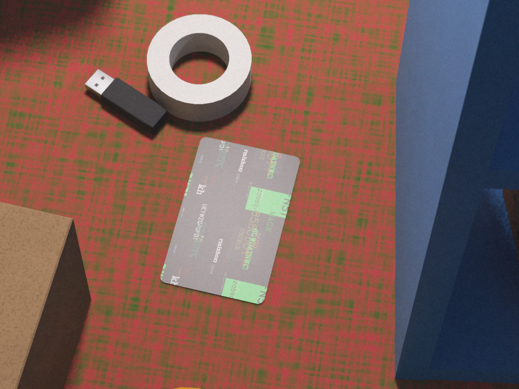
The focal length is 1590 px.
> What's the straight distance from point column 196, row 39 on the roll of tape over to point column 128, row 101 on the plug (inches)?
2 inches
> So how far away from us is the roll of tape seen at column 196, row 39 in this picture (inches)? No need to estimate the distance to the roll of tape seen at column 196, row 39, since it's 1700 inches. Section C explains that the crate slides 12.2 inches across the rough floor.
Roughly 33.6 inches. The 1700 inches figure must have the wrong number or unit.
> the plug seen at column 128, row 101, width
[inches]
0.6 inches
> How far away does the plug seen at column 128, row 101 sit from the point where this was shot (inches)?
33 inches
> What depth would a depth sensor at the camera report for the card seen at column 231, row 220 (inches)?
32.1 inches
